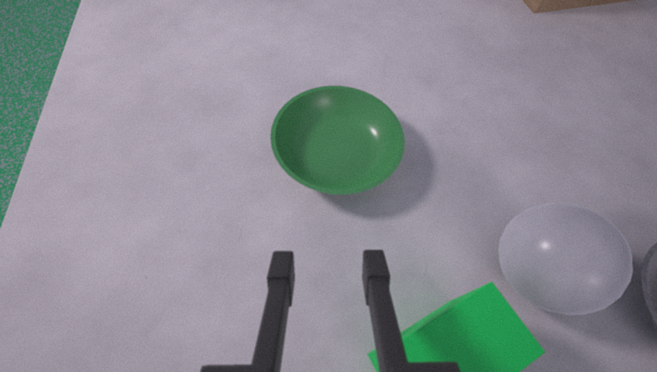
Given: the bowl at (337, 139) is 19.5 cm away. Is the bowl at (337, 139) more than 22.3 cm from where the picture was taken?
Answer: No
